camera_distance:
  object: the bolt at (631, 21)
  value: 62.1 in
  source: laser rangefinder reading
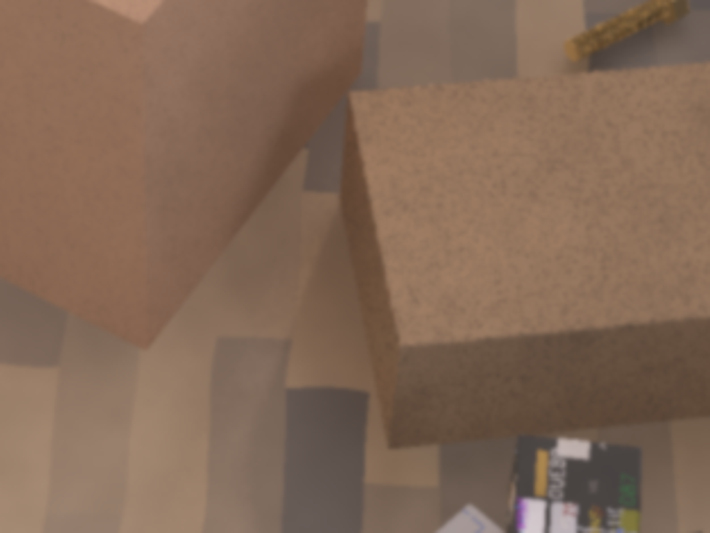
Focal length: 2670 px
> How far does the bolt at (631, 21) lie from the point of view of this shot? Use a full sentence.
The distance between the lens and the bolt at (631, 21) is 62.1 in.
